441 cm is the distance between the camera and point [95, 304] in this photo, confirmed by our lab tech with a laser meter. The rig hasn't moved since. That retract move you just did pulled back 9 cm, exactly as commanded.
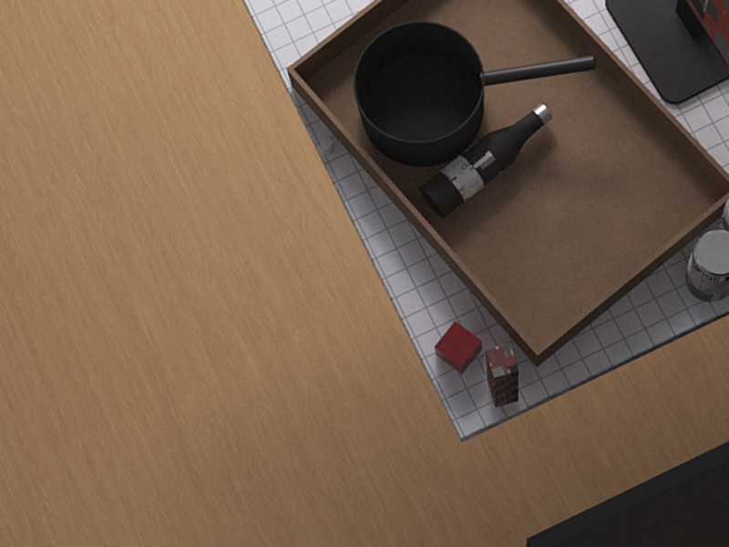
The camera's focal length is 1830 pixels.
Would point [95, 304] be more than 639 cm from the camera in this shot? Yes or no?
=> no
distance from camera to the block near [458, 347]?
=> 315 cm
